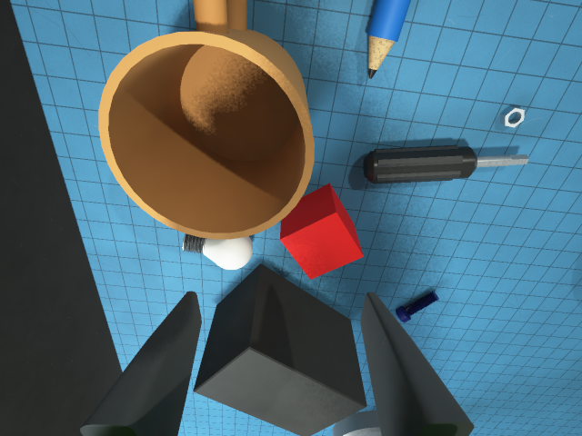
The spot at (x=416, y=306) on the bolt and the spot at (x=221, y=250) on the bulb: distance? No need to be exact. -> 16 centimetres
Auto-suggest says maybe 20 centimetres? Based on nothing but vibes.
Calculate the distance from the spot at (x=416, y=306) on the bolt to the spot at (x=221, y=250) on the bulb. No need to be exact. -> 16 centimetres
